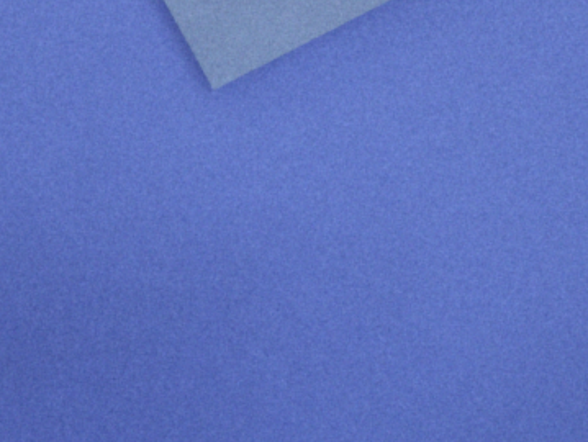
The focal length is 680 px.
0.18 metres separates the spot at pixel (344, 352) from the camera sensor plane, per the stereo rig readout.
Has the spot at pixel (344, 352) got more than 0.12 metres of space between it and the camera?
Yes
